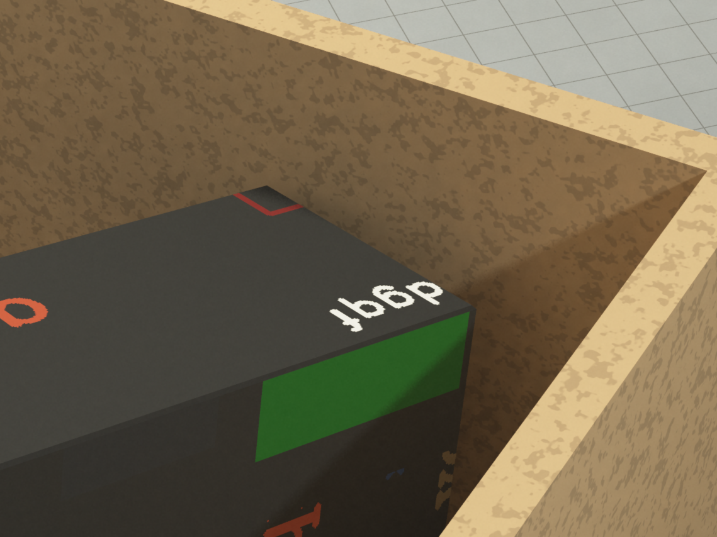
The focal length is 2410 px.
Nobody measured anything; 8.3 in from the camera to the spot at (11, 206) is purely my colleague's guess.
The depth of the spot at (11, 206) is 23.8 in.
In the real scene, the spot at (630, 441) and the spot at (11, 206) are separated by 8.3 in, point to point.
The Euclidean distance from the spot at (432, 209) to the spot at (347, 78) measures 1.4 in.
